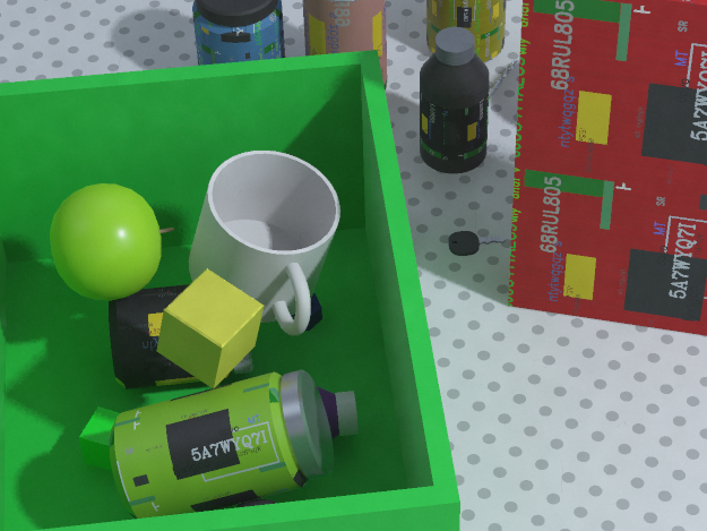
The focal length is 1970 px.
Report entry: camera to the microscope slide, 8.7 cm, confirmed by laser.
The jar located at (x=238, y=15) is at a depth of 155 cm.
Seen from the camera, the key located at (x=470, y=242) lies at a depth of 151 cm.
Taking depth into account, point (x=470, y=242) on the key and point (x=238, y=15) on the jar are 26 cm apart.
